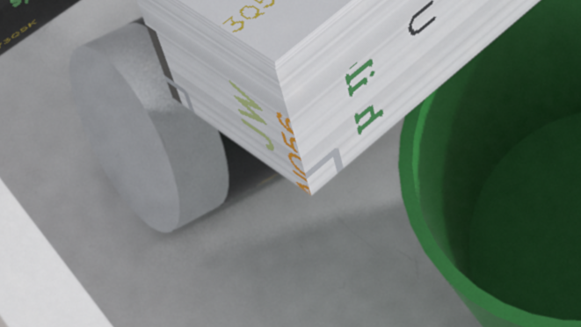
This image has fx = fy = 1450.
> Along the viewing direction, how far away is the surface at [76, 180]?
40.5 centimeters
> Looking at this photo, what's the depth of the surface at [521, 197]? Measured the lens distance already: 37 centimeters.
37 centimeters
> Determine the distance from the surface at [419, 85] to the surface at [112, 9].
18.2 centimeters
